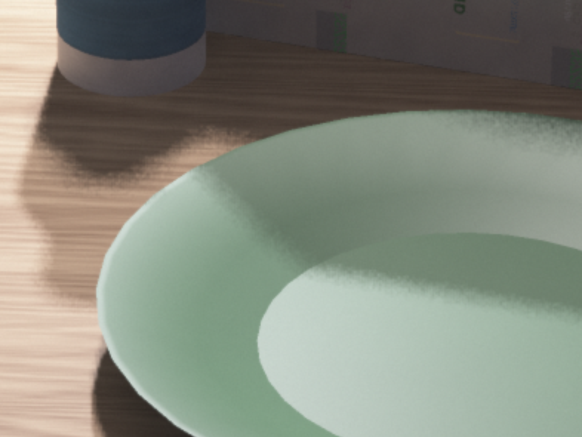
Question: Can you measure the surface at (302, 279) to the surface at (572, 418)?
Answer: 12 cm.

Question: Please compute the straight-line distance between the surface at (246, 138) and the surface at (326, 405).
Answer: 18 cm.

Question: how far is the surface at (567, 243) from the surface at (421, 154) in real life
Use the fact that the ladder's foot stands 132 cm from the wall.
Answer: 6 cm.

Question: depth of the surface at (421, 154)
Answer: 146 cm.

